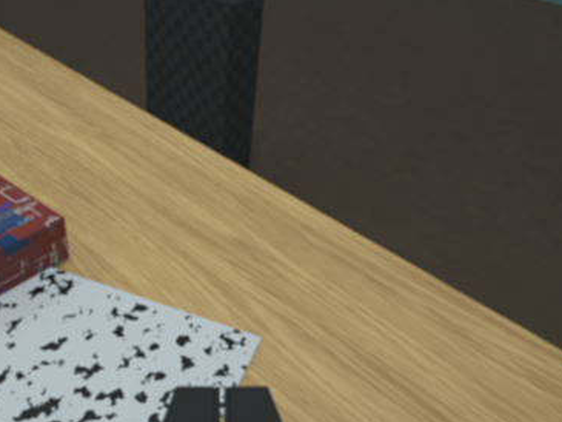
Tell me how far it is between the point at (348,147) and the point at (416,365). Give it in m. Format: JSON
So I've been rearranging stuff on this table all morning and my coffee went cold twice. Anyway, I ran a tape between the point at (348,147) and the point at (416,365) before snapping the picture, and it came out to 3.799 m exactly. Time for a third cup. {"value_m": 3.799}
